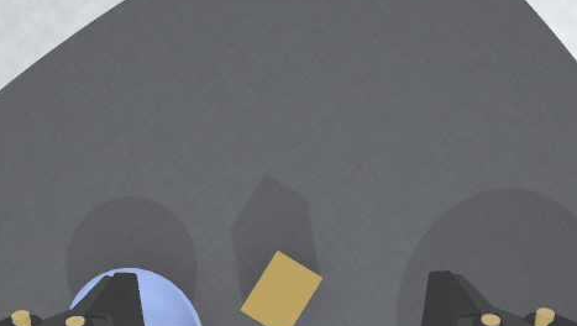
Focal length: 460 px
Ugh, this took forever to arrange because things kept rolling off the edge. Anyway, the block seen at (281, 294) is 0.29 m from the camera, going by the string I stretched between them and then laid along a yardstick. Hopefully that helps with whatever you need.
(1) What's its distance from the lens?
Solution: Depth: 0.29 m.
